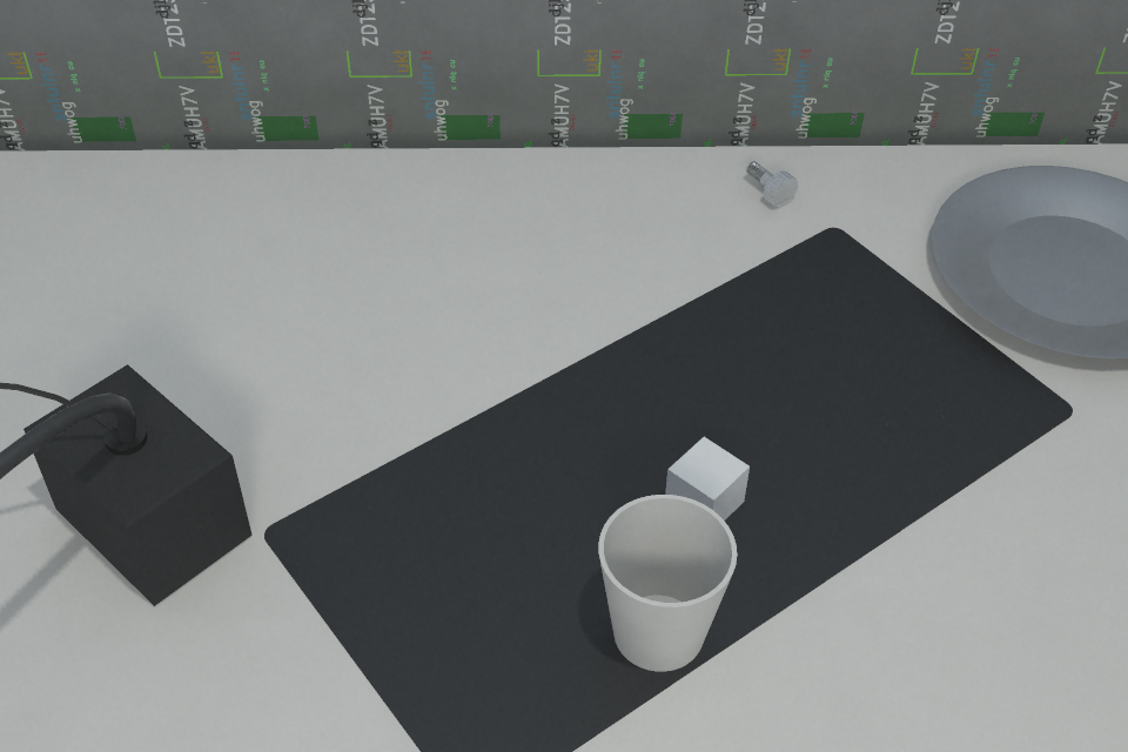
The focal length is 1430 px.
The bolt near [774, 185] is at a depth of 118 cm.
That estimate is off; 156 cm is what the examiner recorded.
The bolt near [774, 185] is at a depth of 156 cm.
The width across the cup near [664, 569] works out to 10 cm.
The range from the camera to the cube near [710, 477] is 125 cm.
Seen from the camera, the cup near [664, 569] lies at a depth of 120 cm.
